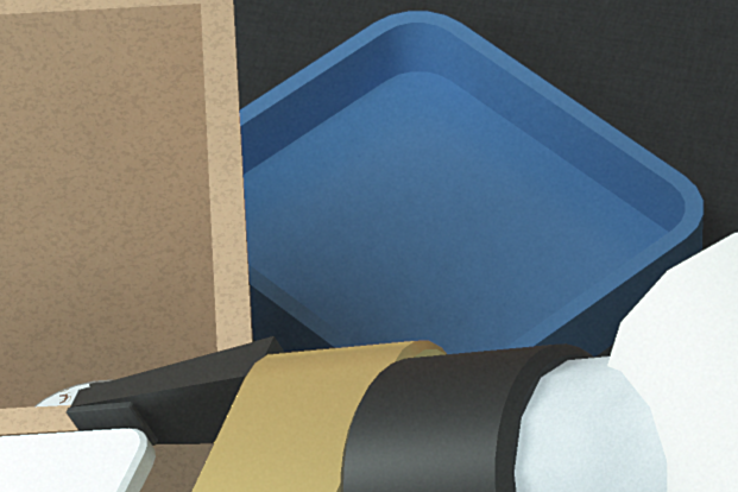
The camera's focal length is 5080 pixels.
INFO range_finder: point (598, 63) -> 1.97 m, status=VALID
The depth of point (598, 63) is 1.97 m.
